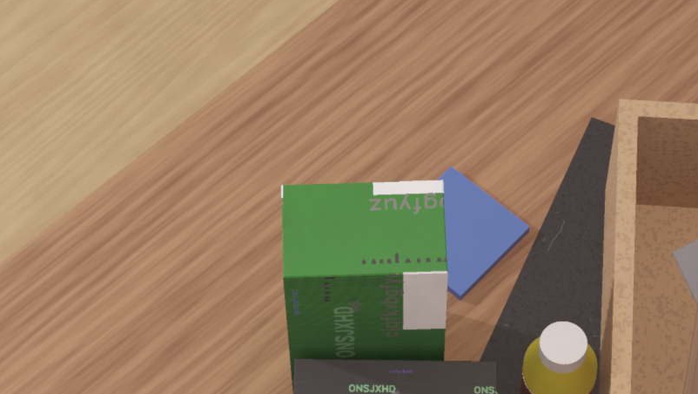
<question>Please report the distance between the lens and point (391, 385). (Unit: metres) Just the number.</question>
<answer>1.55</answer>
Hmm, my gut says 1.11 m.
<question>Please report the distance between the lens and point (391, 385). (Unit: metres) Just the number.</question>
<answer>1.55</answer>
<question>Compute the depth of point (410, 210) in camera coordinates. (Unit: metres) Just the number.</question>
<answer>1.5</answer>
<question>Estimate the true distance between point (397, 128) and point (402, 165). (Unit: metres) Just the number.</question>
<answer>0.03</answer>
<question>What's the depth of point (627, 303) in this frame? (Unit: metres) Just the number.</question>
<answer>1.53</answer>
